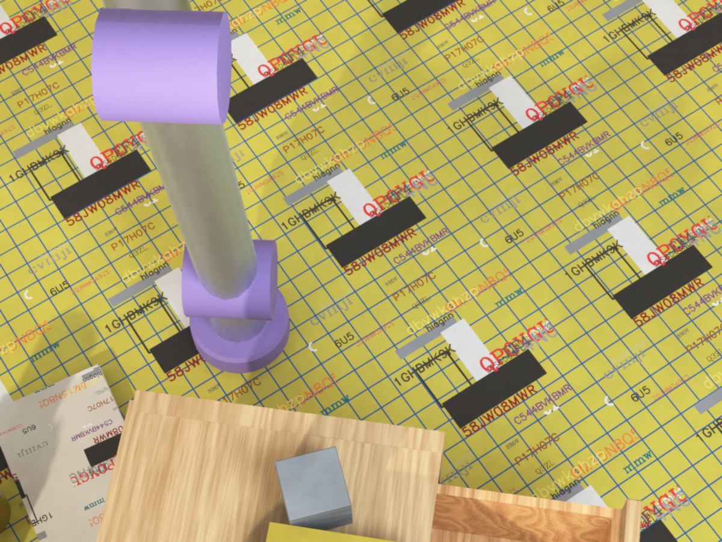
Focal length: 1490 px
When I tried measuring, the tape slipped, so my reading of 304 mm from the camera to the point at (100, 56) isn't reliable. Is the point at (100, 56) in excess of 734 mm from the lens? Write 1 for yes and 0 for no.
1

